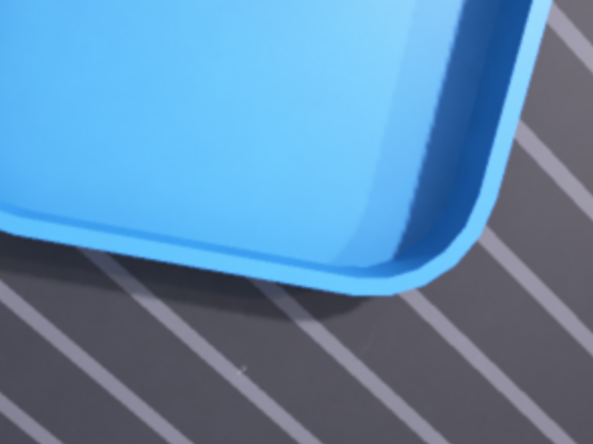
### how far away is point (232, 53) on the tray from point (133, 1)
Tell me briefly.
Somewhere around 4.3 cm.

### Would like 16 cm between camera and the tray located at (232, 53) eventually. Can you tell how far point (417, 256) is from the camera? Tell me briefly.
Maybe 34 cm.

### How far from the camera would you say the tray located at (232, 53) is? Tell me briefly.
The depth is 33.3 cm.

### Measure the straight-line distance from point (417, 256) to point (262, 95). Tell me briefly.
9.1 cm or so.

